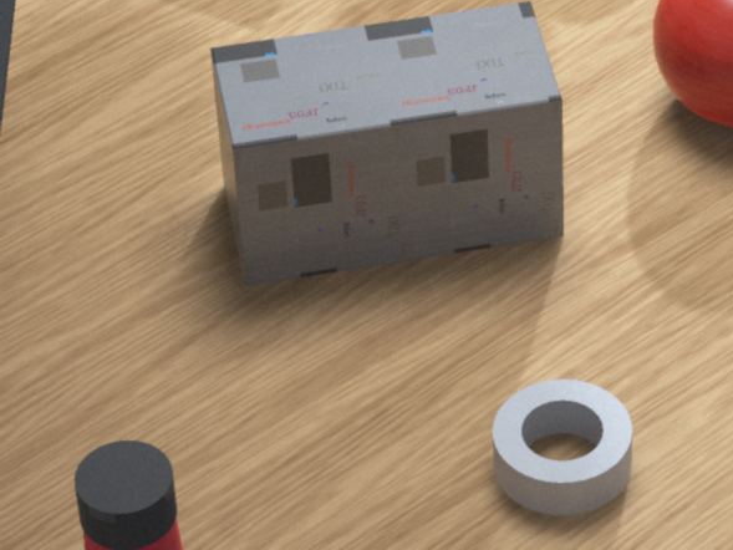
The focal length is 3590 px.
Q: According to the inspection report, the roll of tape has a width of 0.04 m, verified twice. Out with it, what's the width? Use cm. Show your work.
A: Actual size = 4.0 cm (from the question)
No estimate is needed, so the answer is 4.0 cm.
